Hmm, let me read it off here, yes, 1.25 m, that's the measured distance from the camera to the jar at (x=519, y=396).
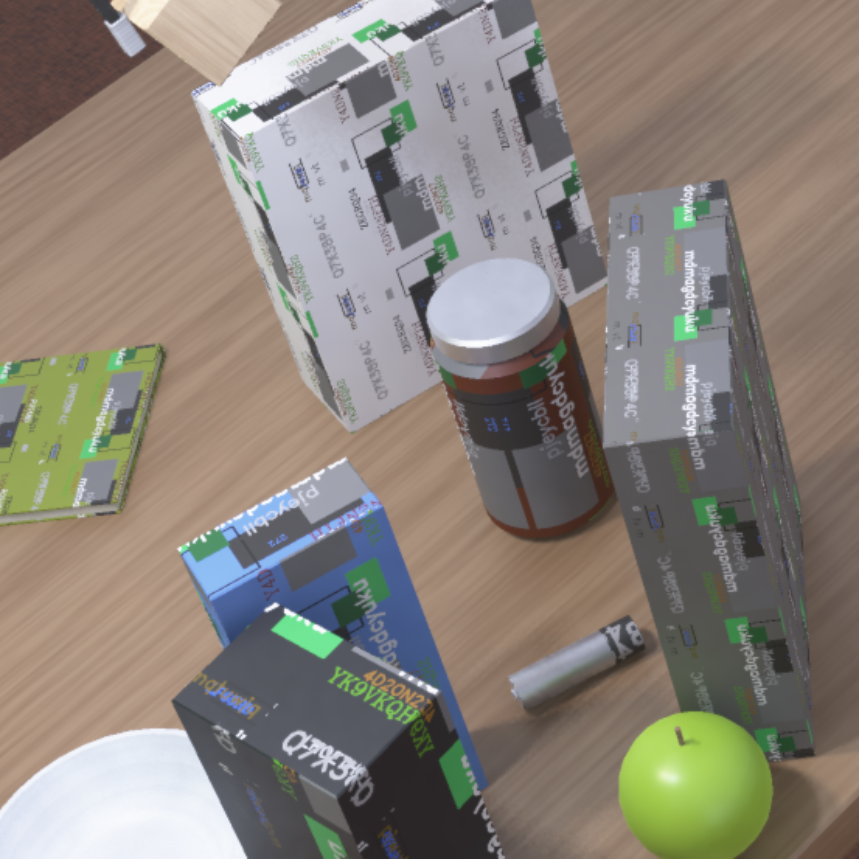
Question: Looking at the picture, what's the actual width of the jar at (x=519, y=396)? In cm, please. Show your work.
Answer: Distance = 125.0 cm (your figure)
Endpoints: (455, 419), (587, 376)
Size in pixels = sqrt((587 - 455)**2 + (419 - 376)**2) = 139 px
Focal length ~ 2560 px
Physical size = distance * size in pixels / focal length = 125.0 * 139 / 2560 = 6.8 cm
